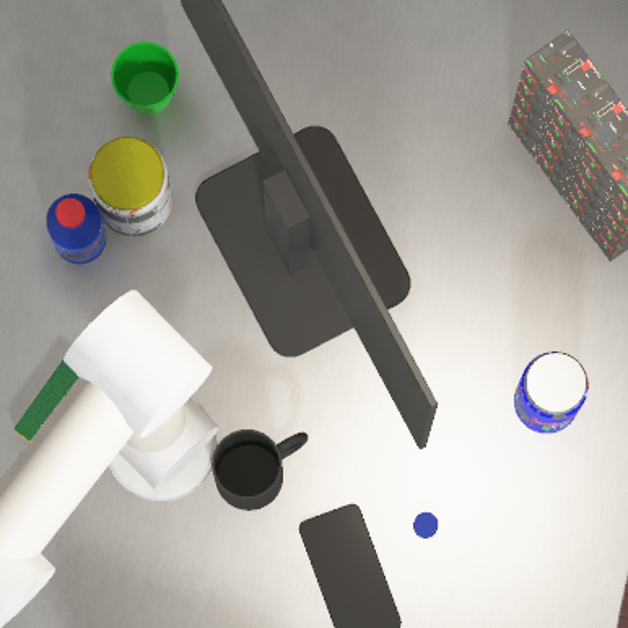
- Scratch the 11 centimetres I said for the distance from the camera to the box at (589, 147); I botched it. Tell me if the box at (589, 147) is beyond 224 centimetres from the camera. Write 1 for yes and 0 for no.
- 1
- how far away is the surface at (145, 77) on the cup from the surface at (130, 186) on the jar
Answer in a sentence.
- My estimate is 21 centimetres.
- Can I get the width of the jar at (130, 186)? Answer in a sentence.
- It measures about 8 centimetres.
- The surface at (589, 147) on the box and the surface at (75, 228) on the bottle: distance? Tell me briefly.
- Around 56 centimetres.
